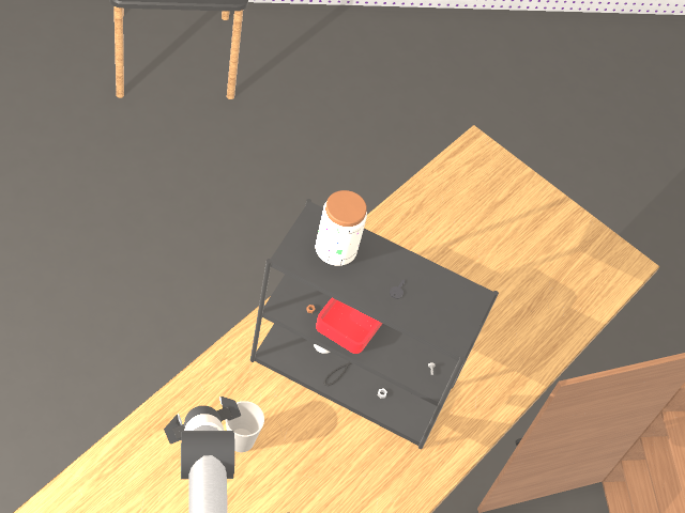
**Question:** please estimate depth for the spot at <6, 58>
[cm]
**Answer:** approximately 409 centimetres

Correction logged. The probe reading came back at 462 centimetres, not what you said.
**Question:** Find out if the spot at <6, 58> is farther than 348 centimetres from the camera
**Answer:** yes

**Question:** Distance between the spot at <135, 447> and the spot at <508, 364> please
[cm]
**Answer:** approximately 102 centimetres

